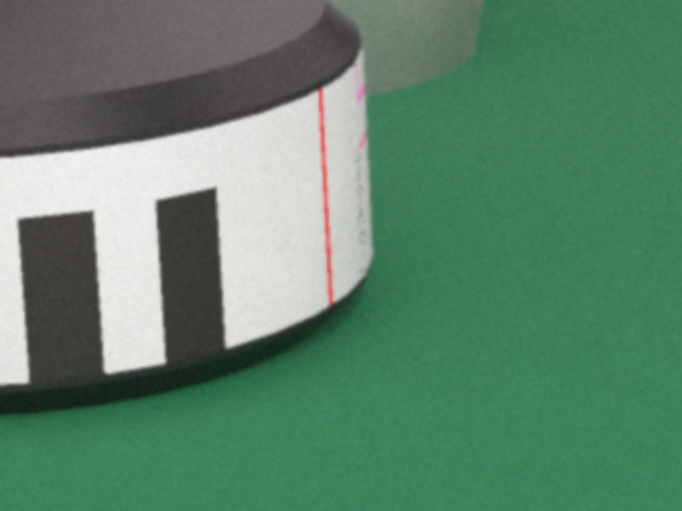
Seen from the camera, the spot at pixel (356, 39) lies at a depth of 0.411 meters.
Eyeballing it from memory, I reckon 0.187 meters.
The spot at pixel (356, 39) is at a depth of 0.411 meters.
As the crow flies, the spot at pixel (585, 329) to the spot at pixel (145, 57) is 0.059 meters.
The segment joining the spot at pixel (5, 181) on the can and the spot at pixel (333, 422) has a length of 0.043 meters.
